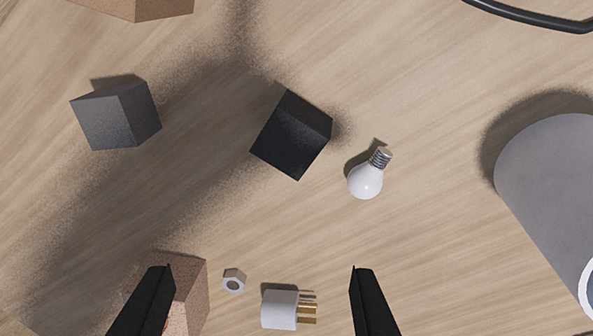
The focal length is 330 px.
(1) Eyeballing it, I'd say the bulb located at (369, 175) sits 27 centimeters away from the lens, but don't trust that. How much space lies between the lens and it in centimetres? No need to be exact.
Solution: 22
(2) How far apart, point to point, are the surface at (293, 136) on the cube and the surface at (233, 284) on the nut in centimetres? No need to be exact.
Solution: 18
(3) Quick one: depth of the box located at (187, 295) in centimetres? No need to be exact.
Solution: 27
